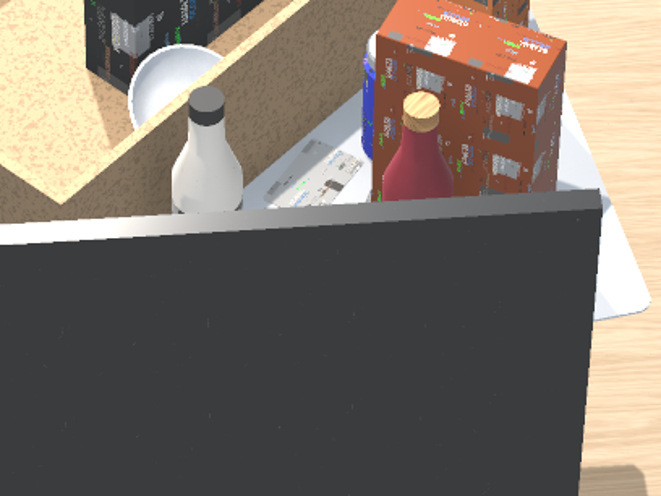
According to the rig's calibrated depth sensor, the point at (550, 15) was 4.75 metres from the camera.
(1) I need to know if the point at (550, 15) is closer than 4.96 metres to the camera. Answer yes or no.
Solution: yes
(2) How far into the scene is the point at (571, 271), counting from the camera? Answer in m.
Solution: about 3.1 metres
